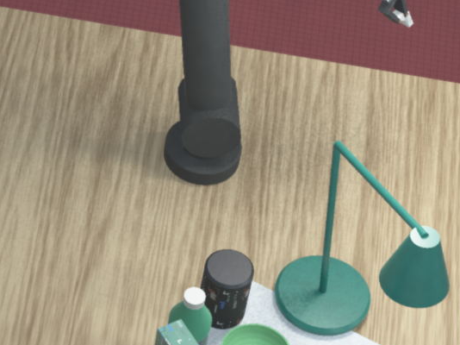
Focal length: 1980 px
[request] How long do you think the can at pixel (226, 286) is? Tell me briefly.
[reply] It's 0.12 meters long.
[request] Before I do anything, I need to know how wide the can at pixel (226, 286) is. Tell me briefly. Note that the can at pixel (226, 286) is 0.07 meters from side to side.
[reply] According to the information above, 0.07 meters.
